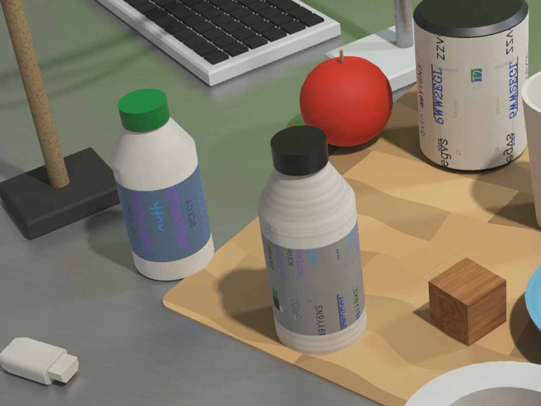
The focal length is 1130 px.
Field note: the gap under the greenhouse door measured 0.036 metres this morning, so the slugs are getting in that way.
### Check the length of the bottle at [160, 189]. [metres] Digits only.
0.12

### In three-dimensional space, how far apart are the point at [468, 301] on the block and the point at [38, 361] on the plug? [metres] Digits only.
0.25

